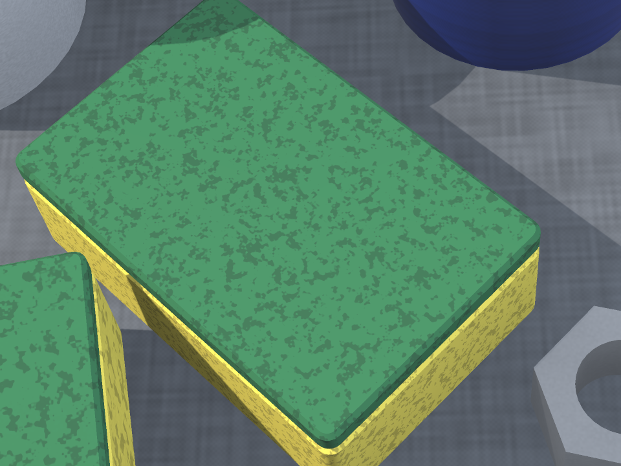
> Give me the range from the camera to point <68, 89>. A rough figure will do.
35cm.
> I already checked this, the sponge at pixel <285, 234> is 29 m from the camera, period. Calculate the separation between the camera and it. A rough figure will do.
29 m can't be right. It looks like about 29cm.
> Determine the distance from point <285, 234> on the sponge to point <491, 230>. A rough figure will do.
4cm.
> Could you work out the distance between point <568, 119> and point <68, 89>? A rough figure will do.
12cm.
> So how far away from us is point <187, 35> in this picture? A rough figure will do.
31cm.
